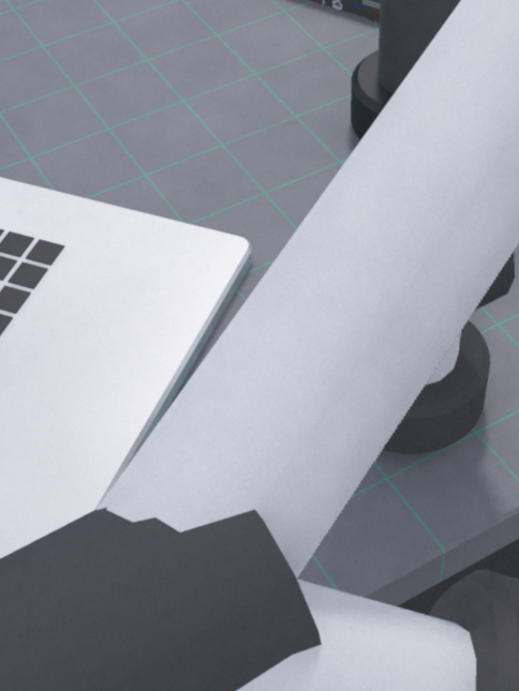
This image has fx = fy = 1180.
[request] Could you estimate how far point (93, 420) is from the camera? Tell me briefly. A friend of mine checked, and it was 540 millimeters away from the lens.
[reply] The camera is 540 millimeters from point (93, 420).
